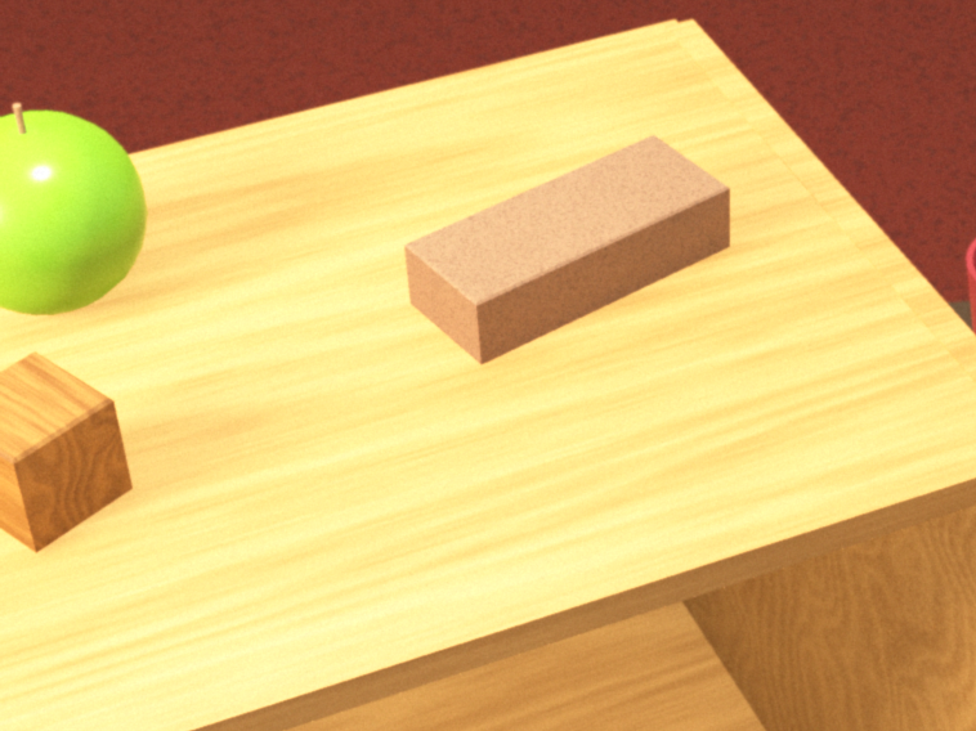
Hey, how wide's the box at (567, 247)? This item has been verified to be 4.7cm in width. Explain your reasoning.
True size = 4.7 cm (given)
So the width is 4.7 cm.
